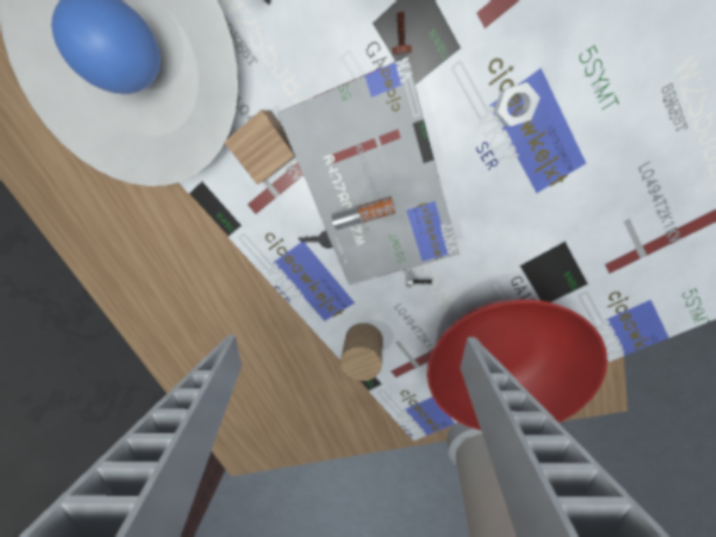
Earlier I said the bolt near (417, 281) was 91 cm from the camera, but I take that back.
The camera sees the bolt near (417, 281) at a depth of 31.8 cm.
